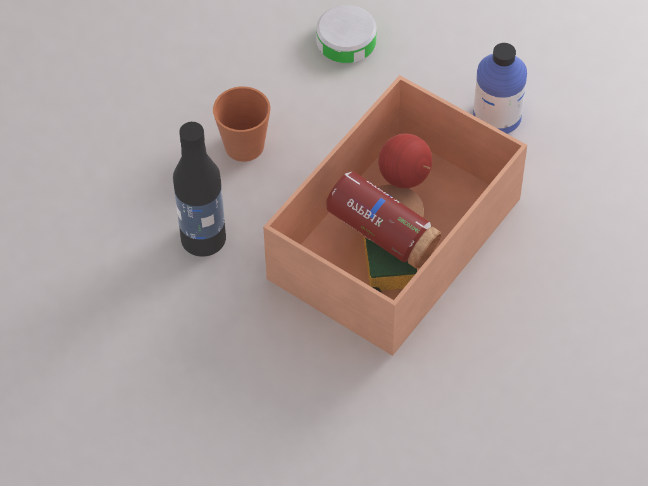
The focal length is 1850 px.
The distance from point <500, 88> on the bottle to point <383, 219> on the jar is 0.27 m.
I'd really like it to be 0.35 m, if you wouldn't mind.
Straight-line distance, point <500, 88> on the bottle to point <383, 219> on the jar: 0.27 m.
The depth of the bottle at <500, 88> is 2.46 m.
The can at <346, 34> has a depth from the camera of 2.6 m.
